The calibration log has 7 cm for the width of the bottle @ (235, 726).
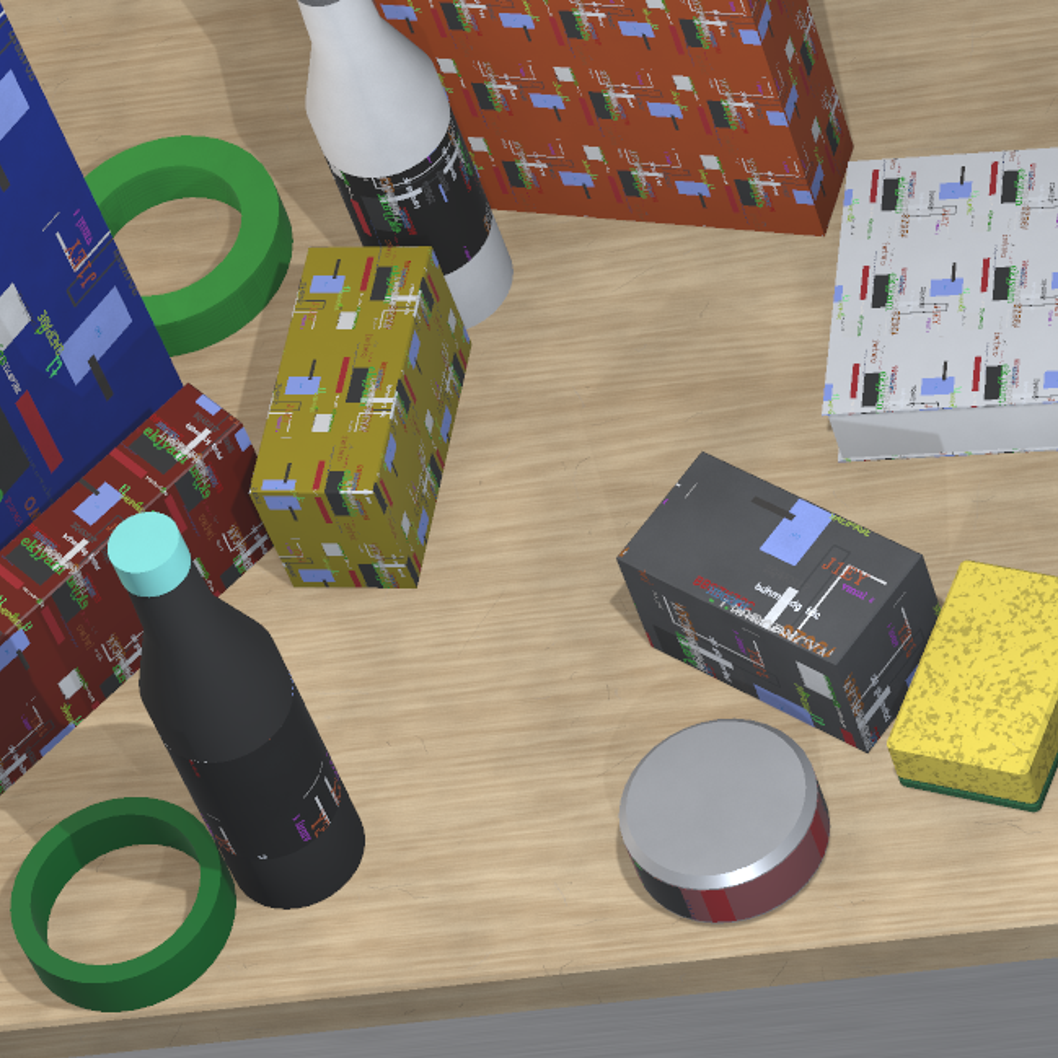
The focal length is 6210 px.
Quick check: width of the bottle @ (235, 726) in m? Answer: 0.07 metres.
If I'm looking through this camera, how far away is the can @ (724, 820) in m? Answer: 3.09 metres.
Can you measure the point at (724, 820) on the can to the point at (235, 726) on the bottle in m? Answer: 0.25 metres.
